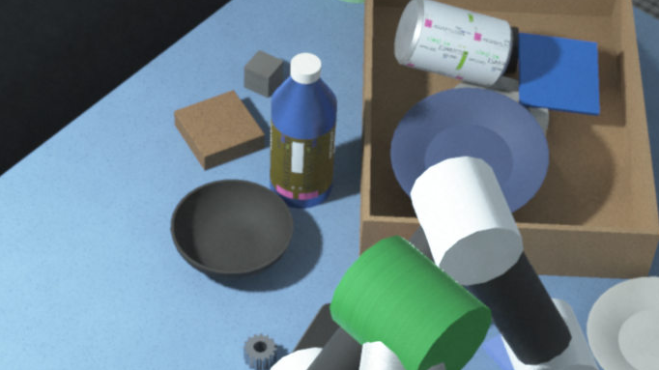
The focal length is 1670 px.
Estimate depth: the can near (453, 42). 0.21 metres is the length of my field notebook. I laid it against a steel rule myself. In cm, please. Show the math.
Physical size ~ 12.2 cm
Endpoints: (398, 27), (508, 57)
Size in pixels = sqrt((508 - 398)**2 + (57 - 27)**2) = 114 px
Distance = focal length * physical size / size in pixels = 1670 * 12.2 / 114 = 178.7 cm
